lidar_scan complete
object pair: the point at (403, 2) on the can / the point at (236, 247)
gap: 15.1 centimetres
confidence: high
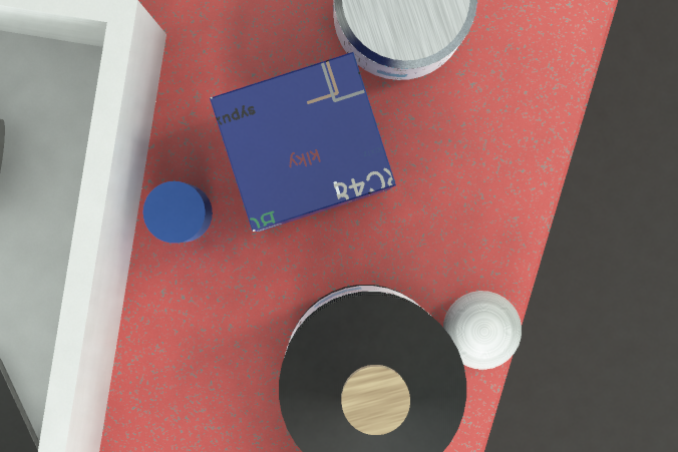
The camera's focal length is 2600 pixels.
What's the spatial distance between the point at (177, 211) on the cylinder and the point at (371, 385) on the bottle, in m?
~0.203 m.
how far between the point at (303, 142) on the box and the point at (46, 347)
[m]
~0.205 m.
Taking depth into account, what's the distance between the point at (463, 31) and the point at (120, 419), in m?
~0.237 m.
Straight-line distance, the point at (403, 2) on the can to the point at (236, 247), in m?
0.151 m.
